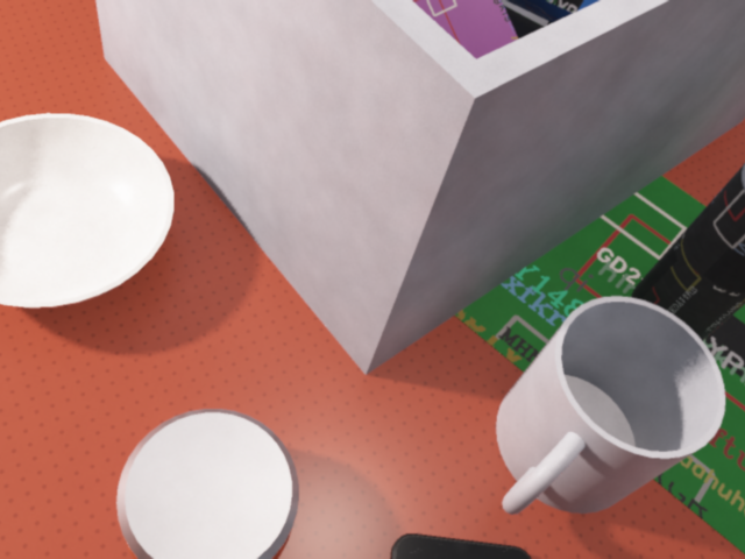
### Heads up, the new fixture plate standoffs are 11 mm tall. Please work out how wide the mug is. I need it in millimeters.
Roughly 83 mm

